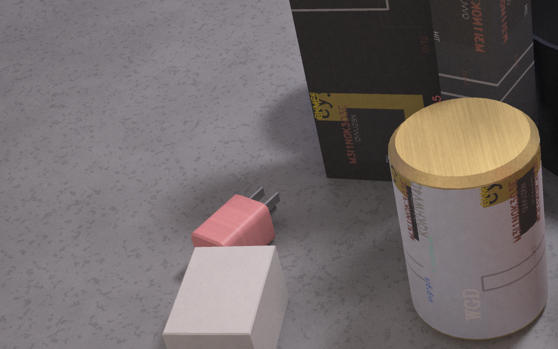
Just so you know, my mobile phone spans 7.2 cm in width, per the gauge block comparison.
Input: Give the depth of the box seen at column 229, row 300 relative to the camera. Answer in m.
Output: Approximately 0.548 metres
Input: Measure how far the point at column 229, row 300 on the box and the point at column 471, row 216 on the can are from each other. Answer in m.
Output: Approximately 0.139 metres
